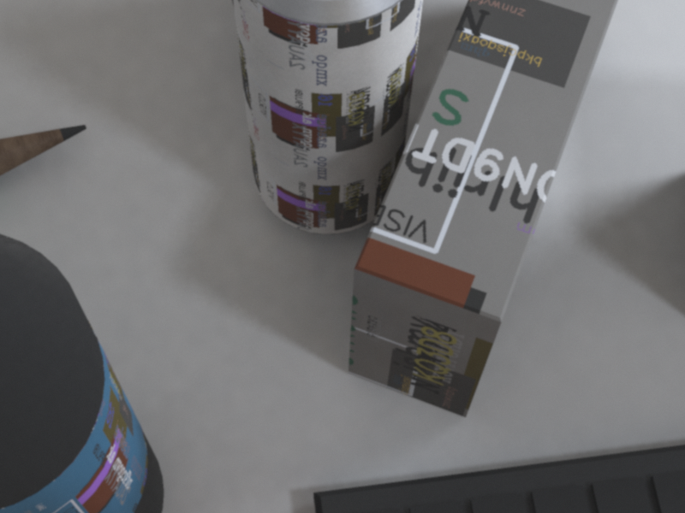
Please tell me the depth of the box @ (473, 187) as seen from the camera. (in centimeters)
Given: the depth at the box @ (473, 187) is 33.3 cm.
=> The answer is 33.3 centimetres.
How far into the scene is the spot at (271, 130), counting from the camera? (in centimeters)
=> That's 36.7 centimetres.
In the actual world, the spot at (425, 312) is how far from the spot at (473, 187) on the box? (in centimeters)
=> Straight line: 3.7 centimetres.
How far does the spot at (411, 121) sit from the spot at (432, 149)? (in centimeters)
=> It comes to 10.8 centimetres.
